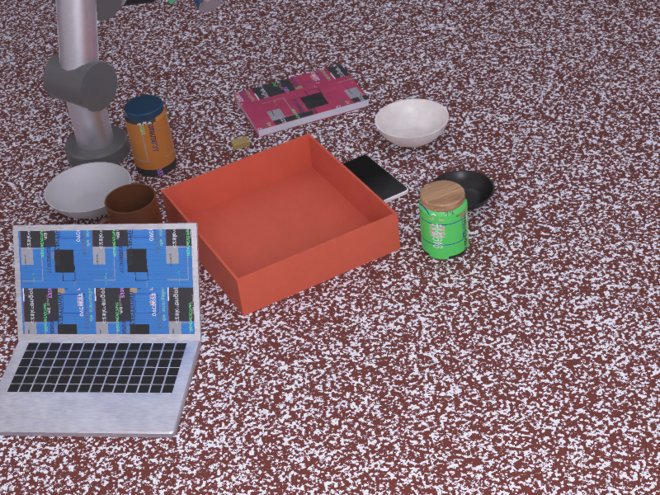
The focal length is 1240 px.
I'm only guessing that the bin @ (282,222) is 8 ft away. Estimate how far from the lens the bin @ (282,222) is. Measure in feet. 7 ft.
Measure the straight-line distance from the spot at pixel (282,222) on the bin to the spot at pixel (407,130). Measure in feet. 1 ft.
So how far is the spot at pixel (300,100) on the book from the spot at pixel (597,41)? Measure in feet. 2 ft.
